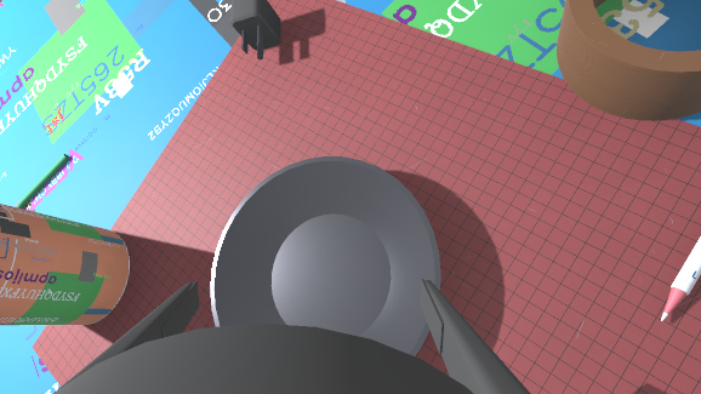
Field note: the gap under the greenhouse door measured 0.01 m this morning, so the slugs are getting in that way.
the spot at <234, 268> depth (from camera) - 0.265 m
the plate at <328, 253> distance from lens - 0.261 m
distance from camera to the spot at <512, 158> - 0.245 m
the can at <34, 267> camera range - 0.246 m
